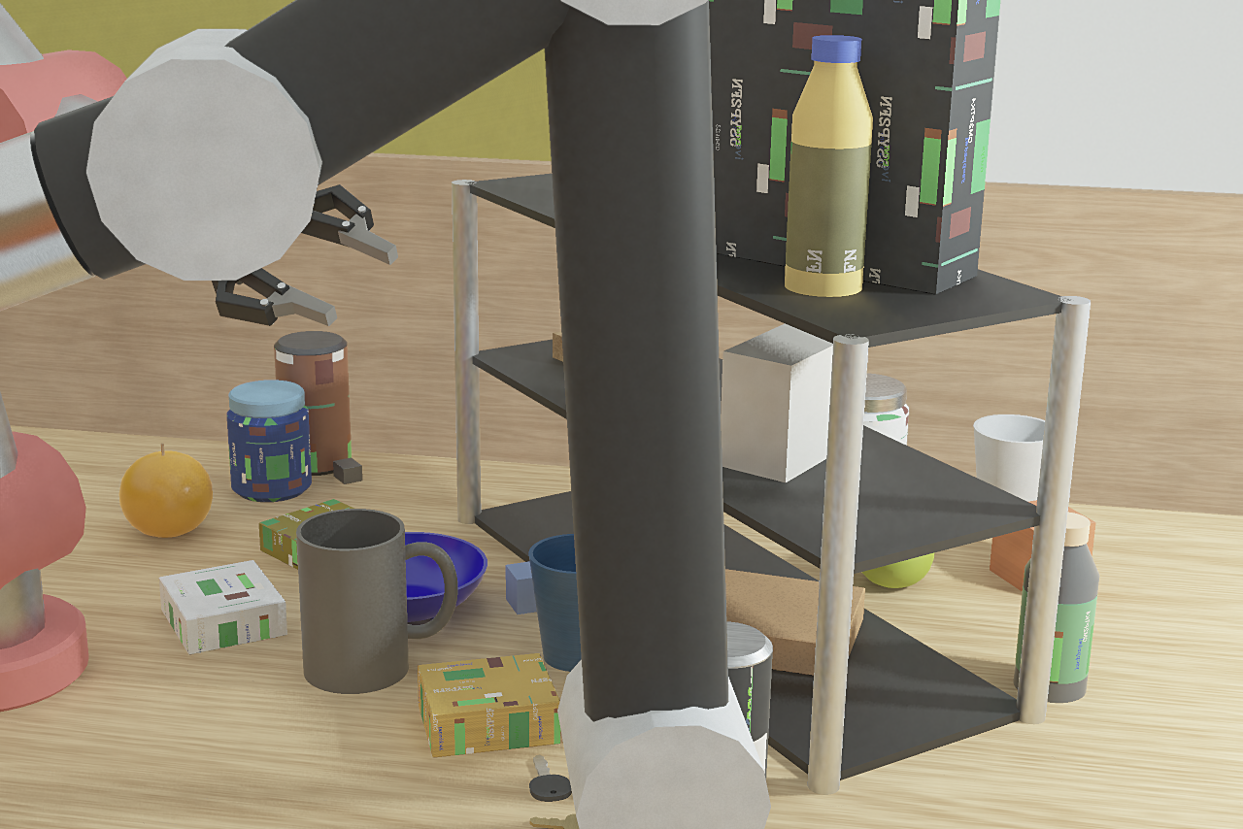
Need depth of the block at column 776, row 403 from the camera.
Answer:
about 116.5 cm
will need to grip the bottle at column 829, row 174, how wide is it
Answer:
about 4.8 cm
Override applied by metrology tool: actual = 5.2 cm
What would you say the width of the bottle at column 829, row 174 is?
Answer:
5.2 cm
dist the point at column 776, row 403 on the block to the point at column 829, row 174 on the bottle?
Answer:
about 19 cm
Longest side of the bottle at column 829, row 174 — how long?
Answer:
about 17.3 cm
